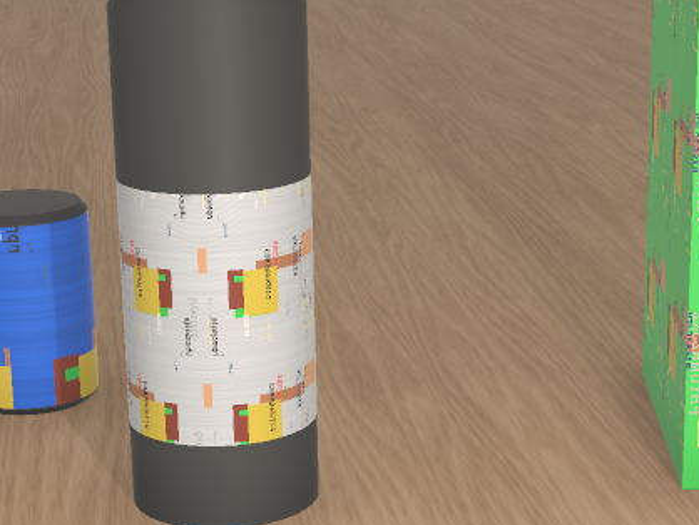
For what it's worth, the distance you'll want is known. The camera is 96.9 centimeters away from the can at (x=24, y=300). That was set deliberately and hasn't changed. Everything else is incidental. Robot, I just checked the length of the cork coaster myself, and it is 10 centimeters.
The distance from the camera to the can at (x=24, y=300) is 96.9 centimeters.
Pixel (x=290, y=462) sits 83.6 centimeters from the camera.
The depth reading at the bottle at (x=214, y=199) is 79.2 centimeters.
